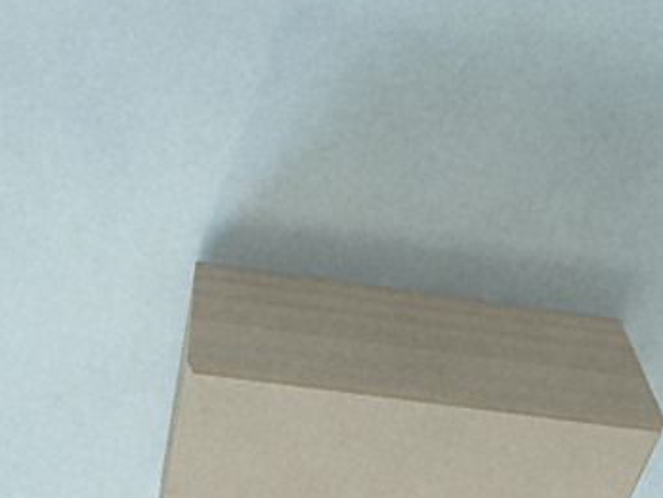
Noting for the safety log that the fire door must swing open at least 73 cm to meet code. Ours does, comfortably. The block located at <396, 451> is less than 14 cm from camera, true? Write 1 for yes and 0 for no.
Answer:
0
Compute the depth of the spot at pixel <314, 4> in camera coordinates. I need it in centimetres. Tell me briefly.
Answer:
Around 16 cm.
